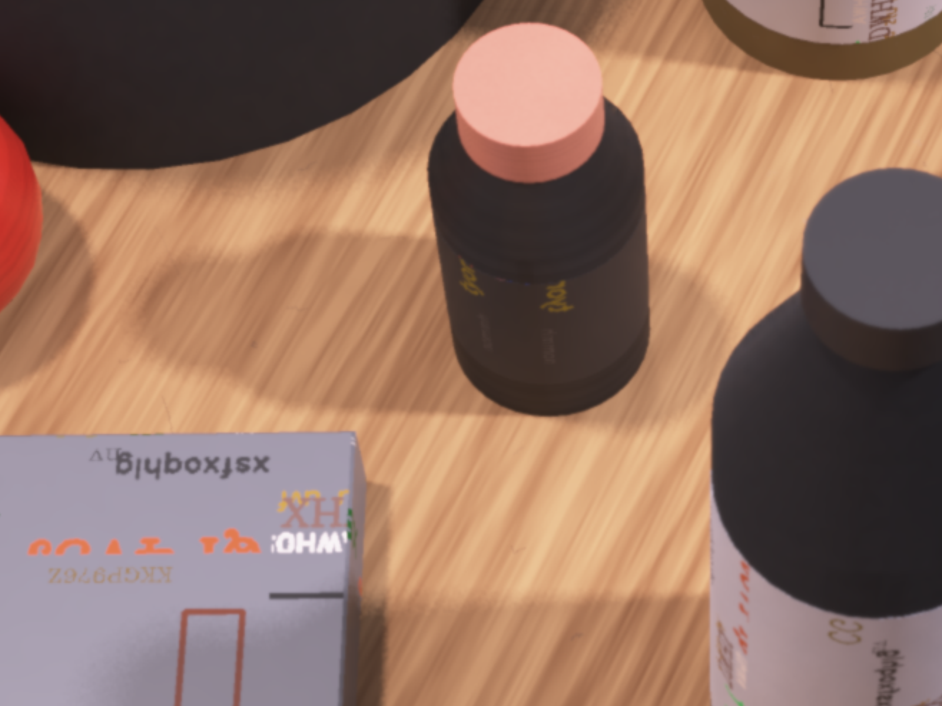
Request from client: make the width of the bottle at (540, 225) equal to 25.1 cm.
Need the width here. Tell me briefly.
About 4.4 cm across.
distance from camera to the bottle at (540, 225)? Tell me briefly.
The camera is 58.7 cm from the bottle at (540, 225).
